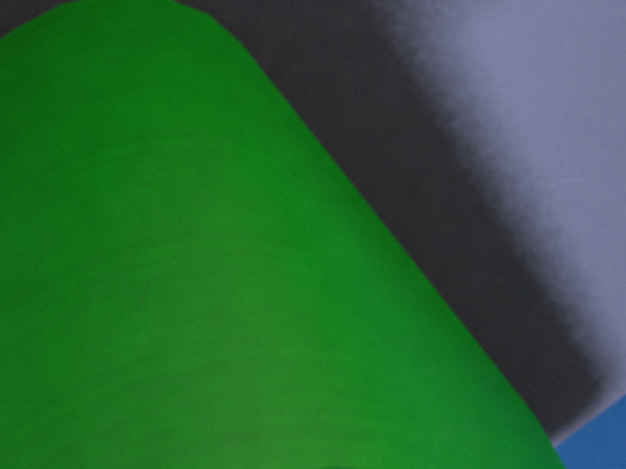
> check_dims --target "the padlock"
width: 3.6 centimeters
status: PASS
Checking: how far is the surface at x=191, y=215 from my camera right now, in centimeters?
6.6
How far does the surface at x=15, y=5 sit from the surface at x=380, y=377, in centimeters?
5.5
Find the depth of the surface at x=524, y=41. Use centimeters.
11.3
